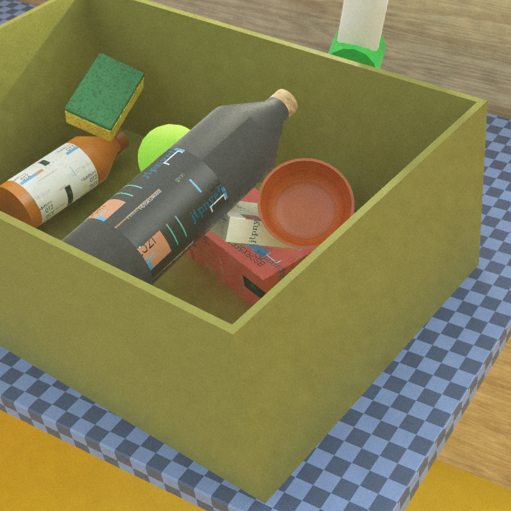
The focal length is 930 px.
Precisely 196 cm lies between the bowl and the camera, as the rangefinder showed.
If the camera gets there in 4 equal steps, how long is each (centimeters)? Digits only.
49
